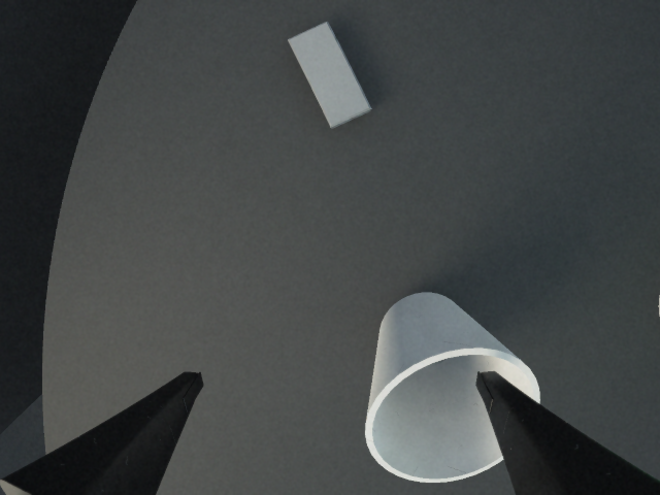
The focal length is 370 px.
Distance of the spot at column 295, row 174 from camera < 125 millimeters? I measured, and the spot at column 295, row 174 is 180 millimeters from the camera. No
